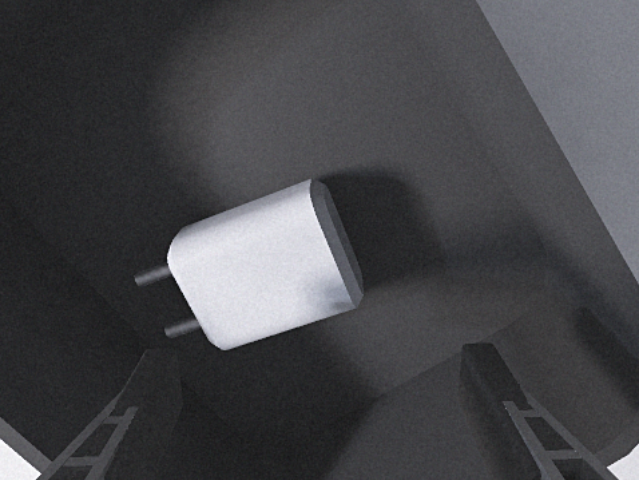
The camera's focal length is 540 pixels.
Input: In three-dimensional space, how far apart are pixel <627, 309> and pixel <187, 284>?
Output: About 4.1 in.
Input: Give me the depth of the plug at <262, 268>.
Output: The depth is 5.6 in.
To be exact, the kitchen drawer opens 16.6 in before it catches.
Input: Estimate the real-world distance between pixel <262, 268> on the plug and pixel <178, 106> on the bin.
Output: They're about 2 in apart.
